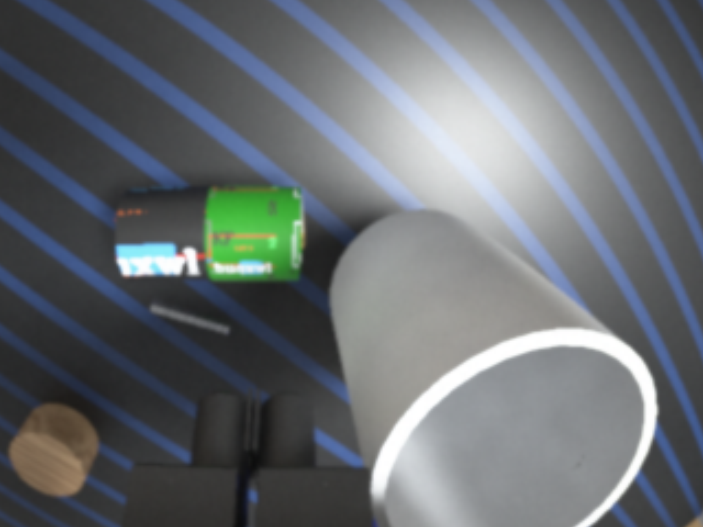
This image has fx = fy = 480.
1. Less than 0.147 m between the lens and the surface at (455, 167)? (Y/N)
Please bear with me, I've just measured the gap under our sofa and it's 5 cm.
N
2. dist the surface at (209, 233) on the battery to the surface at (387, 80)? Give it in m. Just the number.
0.086
